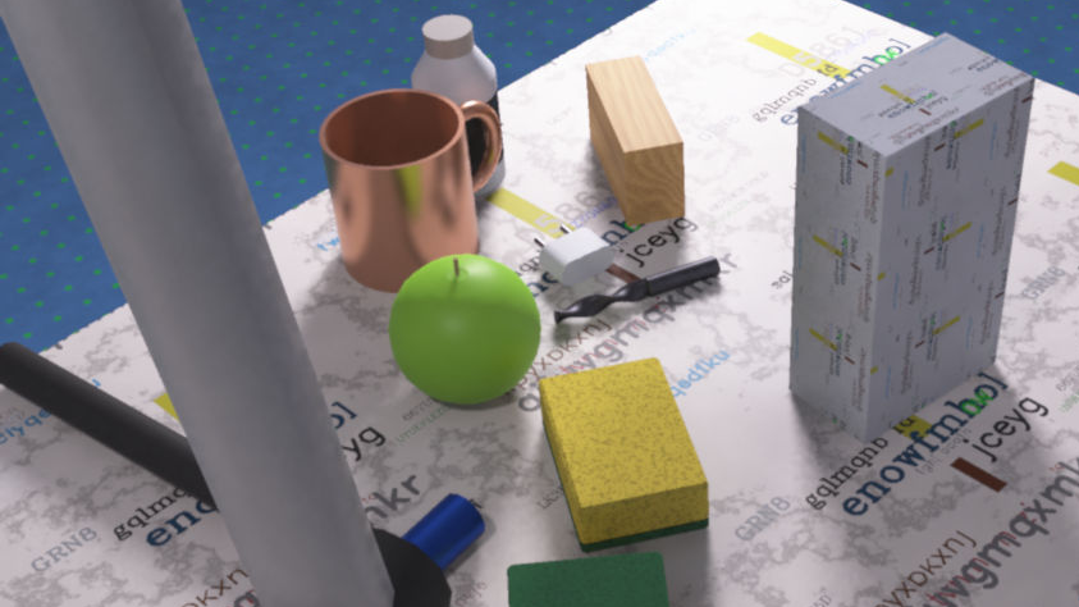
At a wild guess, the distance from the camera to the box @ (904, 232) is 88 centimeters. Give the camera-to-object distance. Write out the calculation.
True span ~ 20.6 cm
Endpoints: (867, 444), (923, 44)
Span in the image = sqrt((923 - 867)**2 + (444 - 44)**2) = 404 px
Focal length ~ 1680 px
Depth = focal length * true span / span in the image = 1680 * 20.6 / 404 = 85.7 cm
